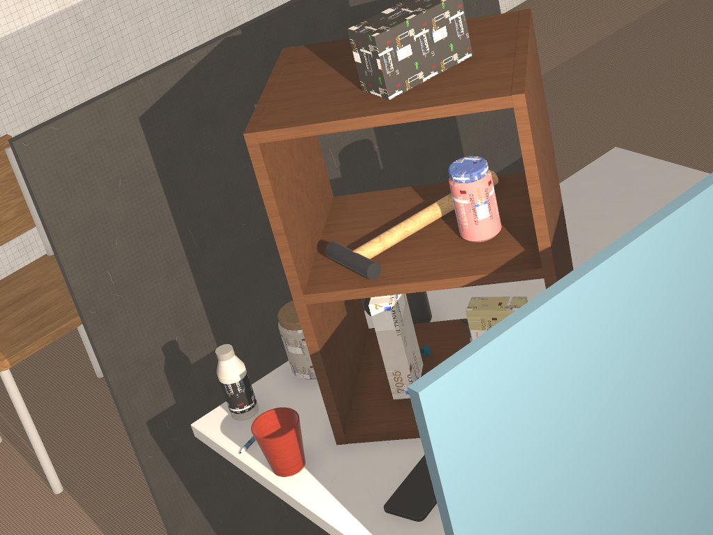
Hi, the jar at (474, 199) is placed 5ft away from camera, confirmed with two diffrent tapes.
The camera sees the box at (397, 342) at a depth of 5.4ft.
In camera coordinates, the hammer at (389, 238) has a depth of 5.2ft.
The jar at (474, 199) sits 5ft from the camera.
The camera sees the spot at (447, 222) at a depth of 5.3ft.
